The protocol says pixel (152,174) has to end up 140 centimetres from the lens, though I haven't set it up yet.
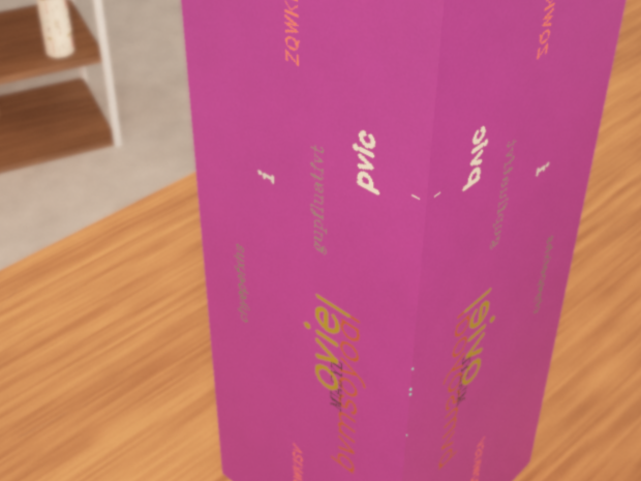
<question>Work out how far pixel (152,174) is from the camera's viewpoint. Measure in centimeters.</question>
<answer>194.2 centimetres</answer>
